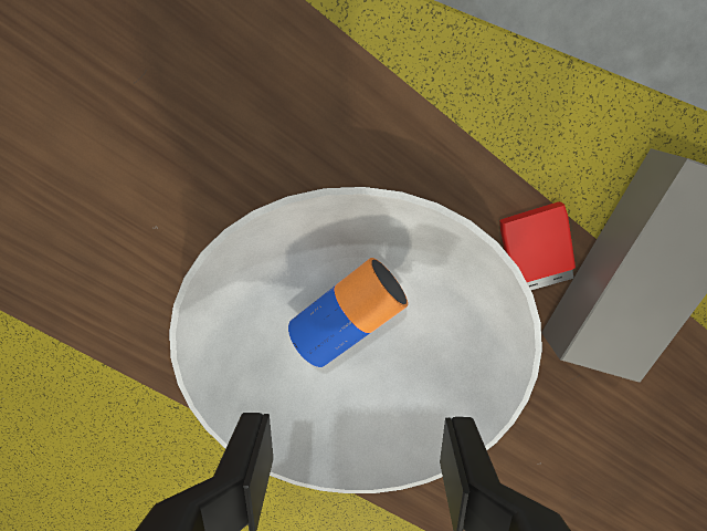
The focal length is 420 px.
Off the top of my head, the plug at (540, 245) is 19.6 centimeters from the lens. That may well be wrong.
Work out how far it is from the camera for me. about 23.4 centimeters
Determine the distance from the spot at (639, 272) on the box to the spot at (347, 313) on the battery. about 15 centimeters
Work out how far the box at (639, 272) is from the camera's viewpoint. about 21.6 centimeters
